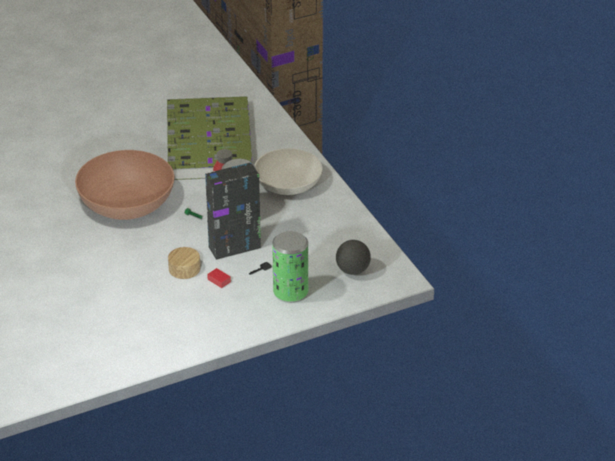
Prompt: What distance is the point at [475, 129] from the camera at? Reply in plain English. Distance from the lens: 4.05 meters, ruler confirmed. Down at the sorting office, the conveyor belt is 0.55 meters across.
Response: It's 4.05 meters away.

